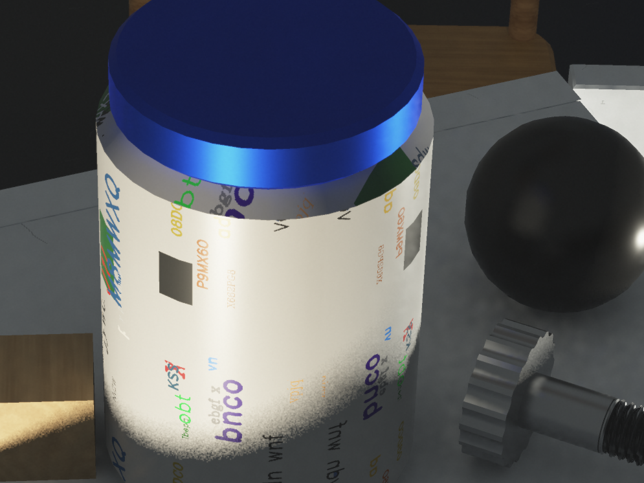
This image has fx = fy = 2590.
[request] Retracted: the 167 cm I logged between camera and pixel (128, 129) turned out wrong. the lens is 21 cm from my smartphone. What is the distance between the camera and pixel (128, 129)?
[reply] Around 62 cm
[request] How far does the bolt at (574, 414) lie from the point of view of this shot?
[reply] Around 68.5 cm
